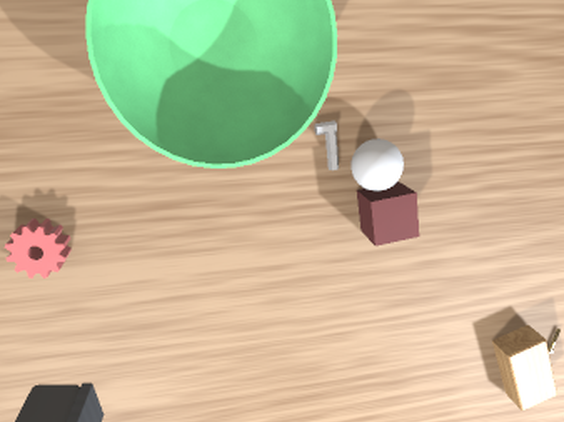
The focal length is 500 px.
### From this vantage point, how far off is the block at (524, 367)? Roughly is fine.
~19 in

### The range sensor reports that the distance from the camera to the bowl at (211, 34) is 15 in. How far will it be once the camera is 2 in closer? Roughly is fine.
13 in

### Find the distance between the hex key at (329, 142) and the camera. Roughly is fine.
~16 in

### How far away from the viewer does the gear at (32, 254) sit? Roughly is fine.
~16 in

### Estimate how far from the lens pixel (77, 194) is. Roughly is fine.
~16 in

